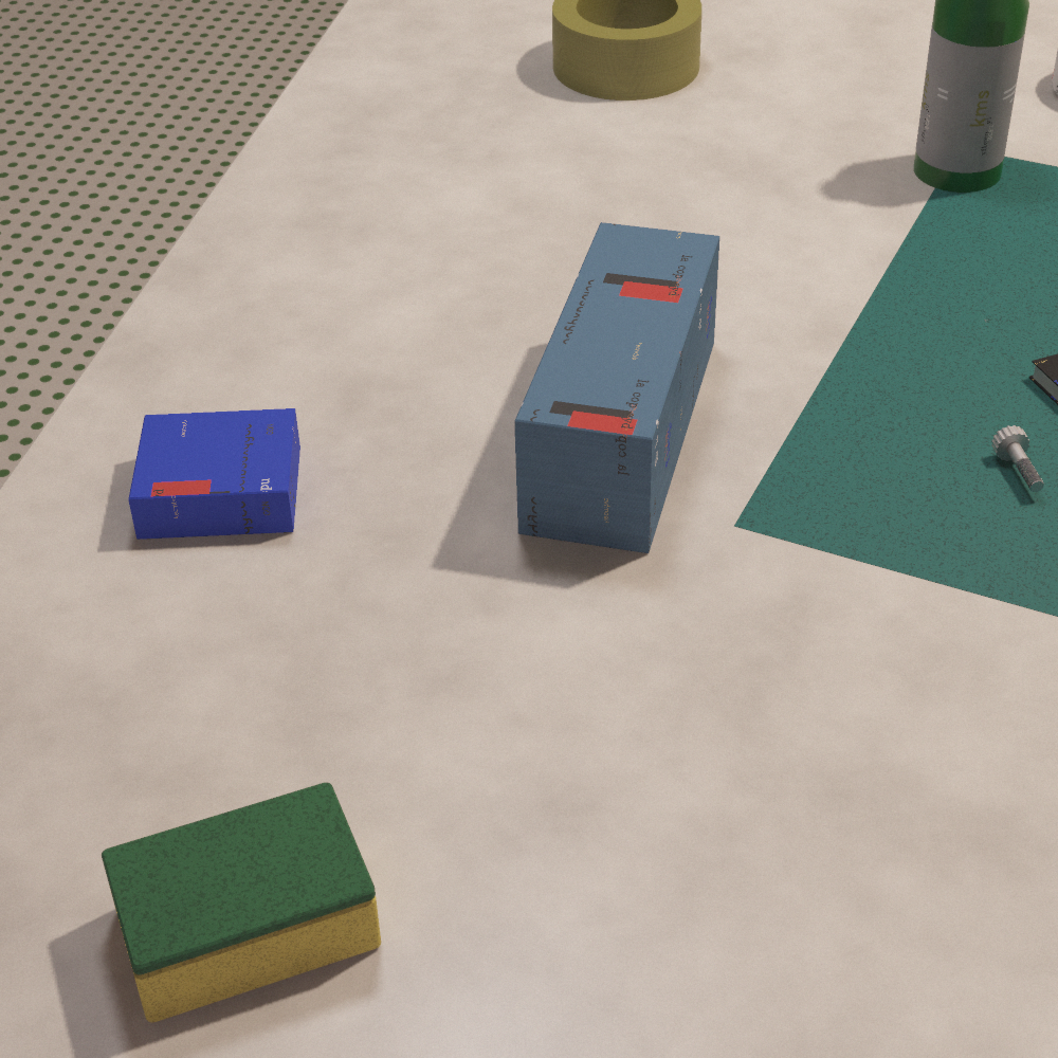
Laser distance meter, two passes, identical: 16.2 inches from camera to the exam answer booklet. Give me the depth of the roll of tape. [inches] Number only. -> 51.6
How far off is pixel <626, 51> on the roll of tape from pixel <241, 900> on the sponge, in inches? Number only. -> 30.9
